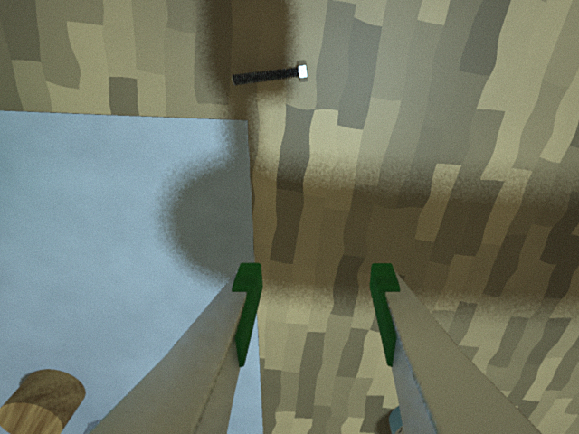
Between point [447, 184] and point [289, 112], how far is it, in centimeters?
~9.2cm
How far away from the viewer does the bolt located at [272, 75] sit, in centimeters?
~14.8cm
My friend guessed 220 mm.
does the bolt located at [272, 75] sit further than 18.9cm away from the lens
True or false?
False
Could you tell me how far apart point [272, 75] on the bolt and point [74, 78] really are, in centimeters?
~9cm
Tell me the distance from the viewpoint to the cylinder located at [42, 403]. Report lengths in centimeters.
~22cm
